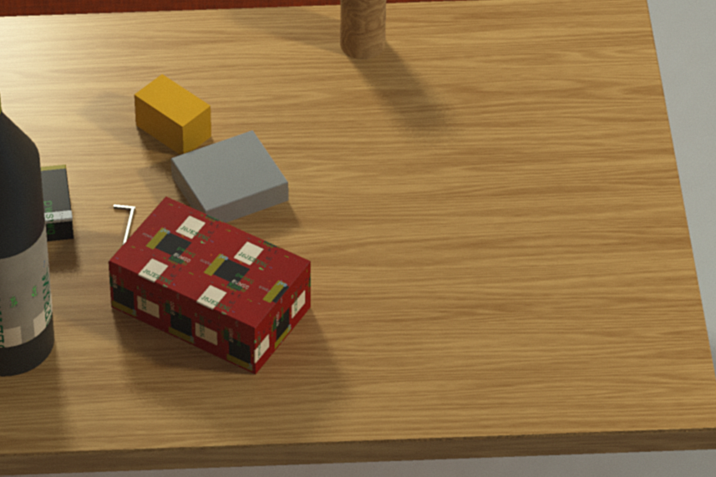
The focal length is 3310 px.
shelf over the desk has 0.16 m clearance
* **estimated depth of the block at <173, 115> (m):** 3.16
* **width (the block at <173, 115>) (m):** 0.06
